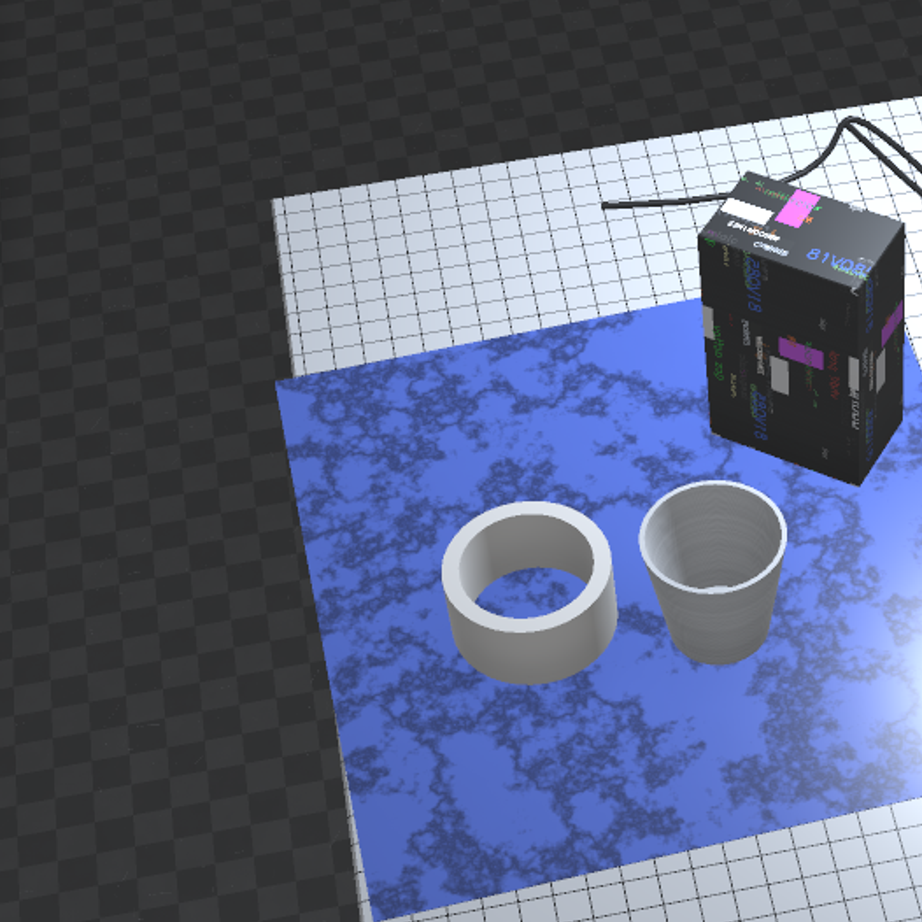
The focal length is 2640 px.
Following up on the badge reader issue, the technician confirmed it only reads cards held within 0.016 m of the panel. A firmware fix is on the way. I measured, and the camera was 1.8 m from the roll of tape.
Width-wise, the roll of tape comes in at 0.1 m.
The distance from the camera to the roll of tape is 1.8 m.
